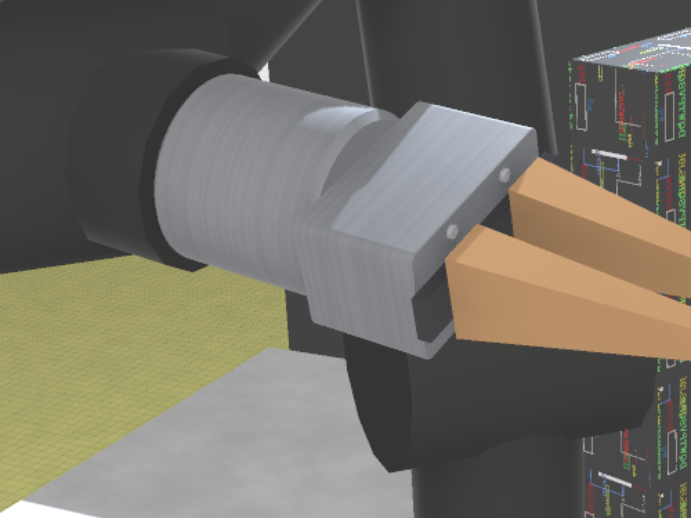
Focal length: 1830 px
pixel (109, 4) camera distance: 69 centimetres
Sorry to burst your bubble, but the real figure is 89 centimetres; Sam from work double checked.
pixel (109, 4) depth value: 89 centimetres
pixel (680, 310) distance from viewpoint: 73 centimetres
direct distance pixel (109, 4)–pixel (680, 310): 33 centimetres
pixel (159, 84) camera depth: 85 centimetres
